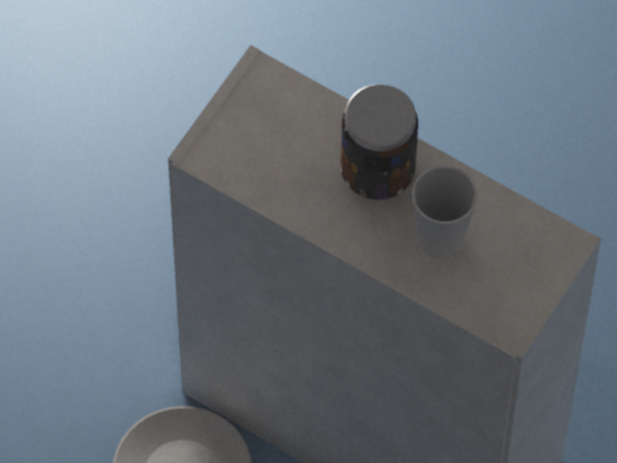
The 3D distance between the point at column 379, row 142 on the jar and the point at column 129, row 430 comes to 0.8 meters.
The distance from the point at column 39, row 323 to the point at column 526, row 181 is 0.67 meters.
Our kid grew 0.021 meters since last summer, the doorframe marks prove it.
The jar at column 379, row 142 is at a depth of 4.01 meters.
